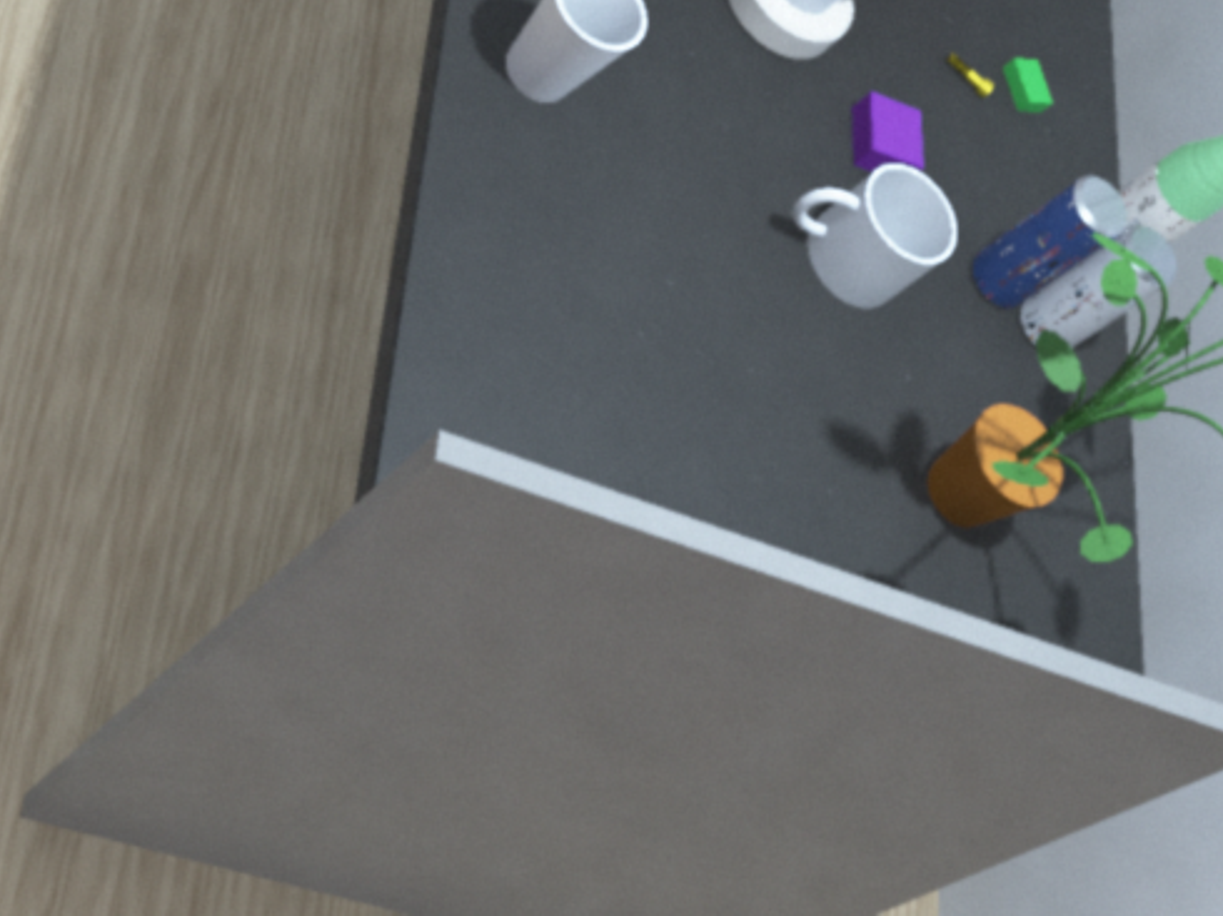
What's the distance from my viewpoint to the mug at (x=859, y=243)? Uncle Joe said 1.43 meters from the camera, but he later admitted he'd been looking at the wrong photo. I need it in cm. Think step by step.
Physical size ≈ 11.3 cm
Opposite edges: (815, 263), (944, 198)
Size in the image = √((944 − 815)² + (263 − 198)²) = 144 px
Focal length ≈ 2330 px
Depth = focal length × physical size / size in the image = 2330 × 11.3 / 144 = 182.8 cm
